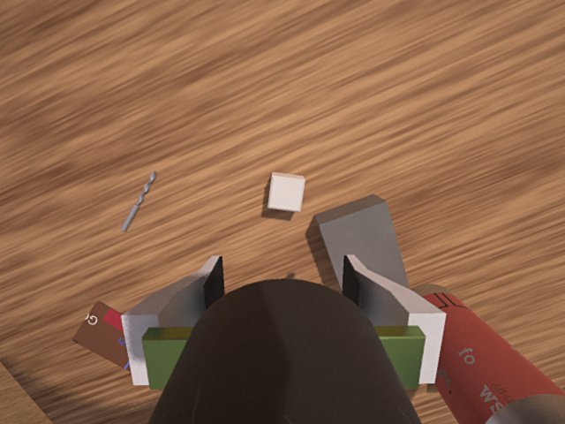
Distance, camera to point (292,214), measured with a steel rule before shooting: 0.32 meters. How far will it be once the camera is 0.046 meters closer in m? 0.274 meters
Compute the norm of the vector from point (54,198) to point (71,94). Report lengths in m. 0.119 meters
